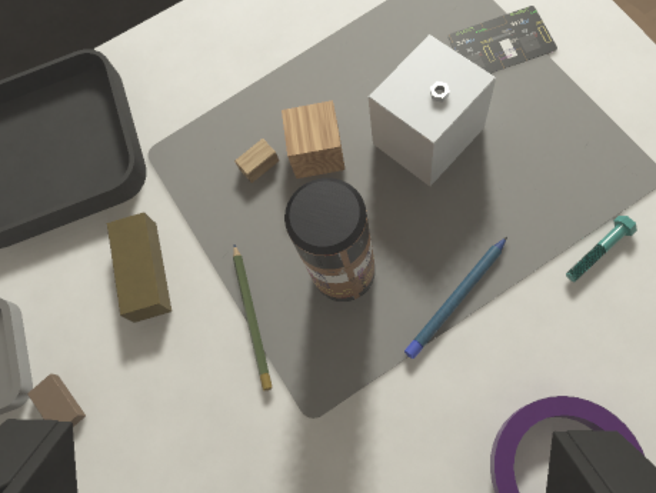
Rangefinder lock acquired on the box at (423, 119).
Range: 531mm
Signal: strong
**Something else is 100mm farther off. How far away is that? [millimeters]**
631mm.

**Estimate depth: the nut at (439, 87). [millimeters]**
535mm.

